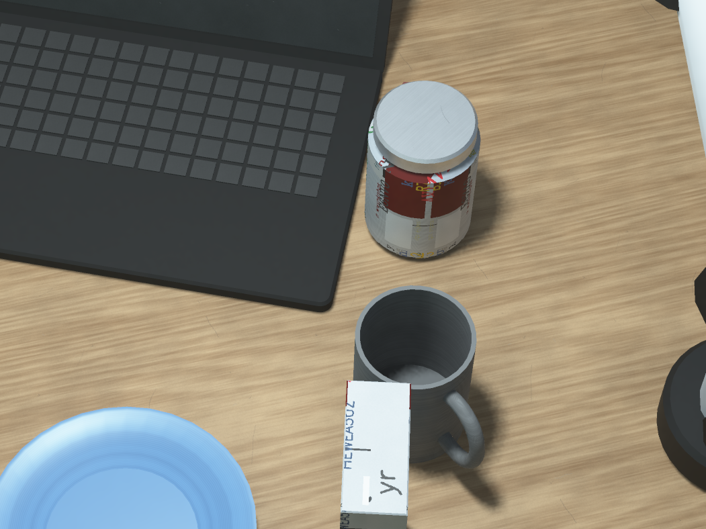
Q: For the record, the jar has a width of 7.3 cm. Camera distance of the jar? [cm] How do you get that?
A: True span ≈ 7.3 cm (from the question)
Edges: (366, 162), (476, 176)
Span in the image = √((476 - 366)² + (176 - 162)²) = 111 px
Focal length ≈ 1960 px
Depth = focal length × true span / span in the image = 1960 × 7.3 / 111 = 128.9 cm
